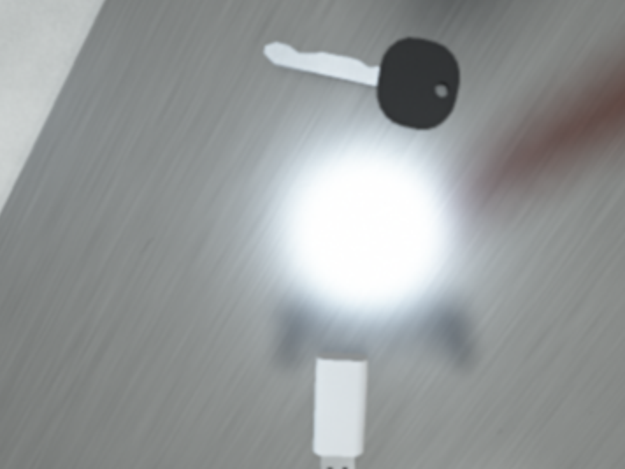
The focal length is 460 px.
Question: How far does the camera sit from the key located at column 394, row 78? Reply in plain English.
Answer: The distance from the camera to the key located at column 394, row 78 is 5.8 inches.

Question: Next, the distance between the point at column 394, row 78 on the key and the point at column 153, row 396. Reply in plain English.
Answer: A string stretched from the point at column 394, row 78 on the key to the point at column 153, row 396 would measure 5.2 inches.

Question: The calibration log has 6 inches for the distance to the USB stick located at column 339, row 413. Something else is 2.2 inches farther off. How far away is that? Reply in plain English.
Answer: That comes to 8.2 inches.

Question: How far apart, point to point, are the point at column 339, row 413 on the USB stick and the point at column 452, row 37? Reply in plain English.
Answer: In the real scene, the point at column 339, row 413 on the USB stick and the point at column 452, row 37 are separated by 4.9 inches, point to point.

